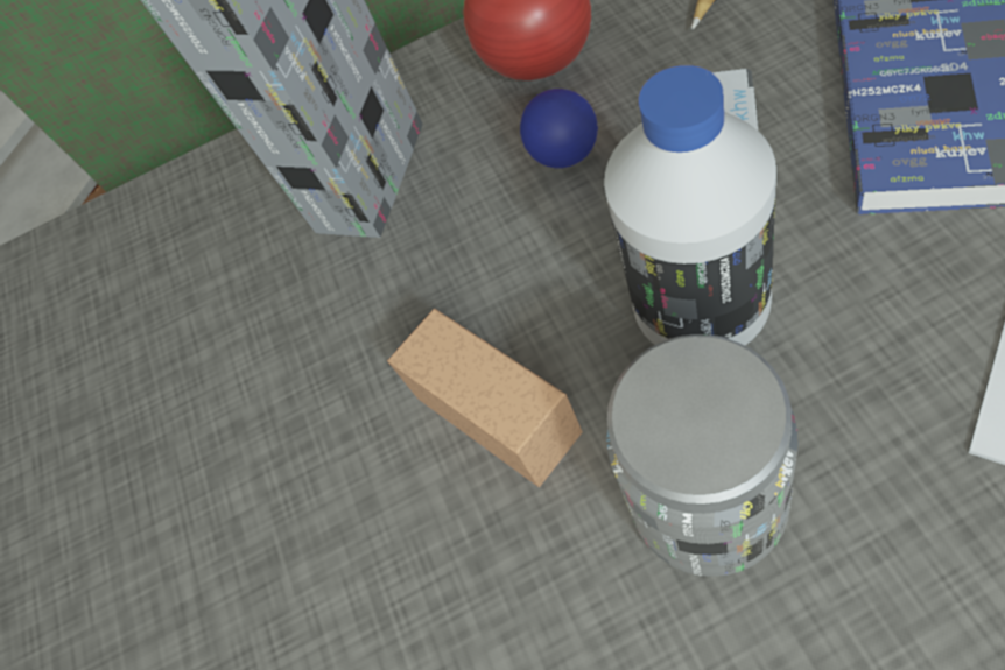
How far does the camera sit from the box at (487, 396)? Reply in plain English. Approximately 36.5 cm.
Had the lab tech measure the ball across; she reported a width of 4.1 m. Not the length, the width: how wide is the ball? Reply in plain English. I think there's been a mix-up: it looks like 4.1 cm, not 4.1 m.
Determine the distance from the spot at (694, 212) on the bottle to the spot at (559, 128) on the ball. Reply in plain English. Around 15.1 cm.
